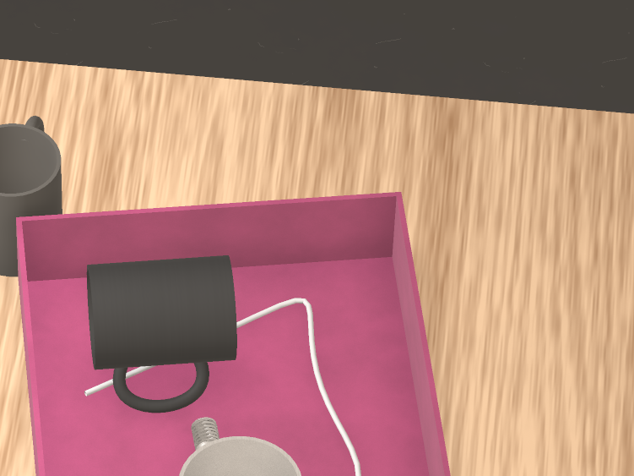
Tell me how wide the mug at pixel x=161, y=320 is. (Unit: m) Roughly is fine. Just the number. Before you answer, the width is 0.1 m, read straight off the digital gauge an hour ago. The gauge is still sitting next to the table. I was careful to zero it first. 0.1
